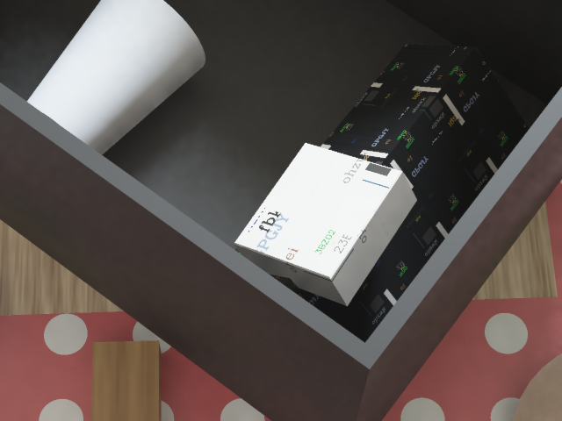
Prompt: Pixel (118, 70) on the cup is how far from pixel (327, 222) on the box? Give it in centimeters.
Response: A string stretched from pixel (327, 222) on the box to pixel (118, 70) on the cup would measure 18.5 cm.

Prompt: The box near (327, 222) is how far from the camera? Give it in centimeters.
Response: The box near (327, 222) sits 80.7 cm from the camera.

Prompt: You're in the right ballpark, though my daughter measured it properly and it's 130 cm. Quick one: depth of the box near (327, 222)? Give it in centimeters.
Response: The depth of the box near (327, 222) is 130 cm.

